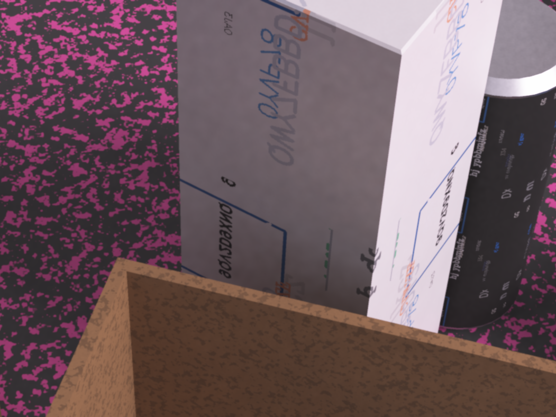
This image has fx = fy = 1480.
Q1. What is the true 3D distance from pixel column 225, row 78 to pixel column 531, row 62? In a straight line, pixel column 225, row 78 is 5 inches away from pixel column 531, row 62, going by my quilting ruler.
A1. 5 inches

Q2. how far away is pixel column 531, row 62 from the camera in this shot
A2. About 21.1 inches

